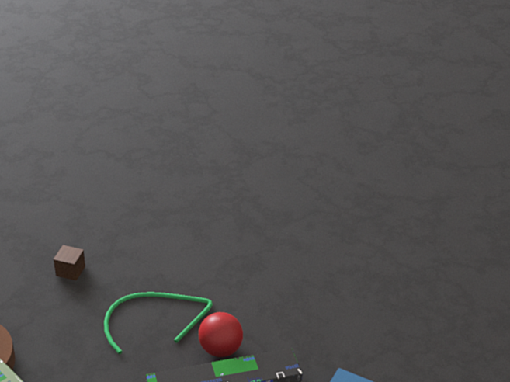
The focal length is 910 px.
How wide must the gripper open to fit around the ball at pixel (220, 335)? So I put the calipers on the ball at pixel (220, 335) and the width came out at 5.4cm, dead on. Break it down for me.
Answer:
Actual size = 5.4 cm, as given
Answer: 5.4 cm
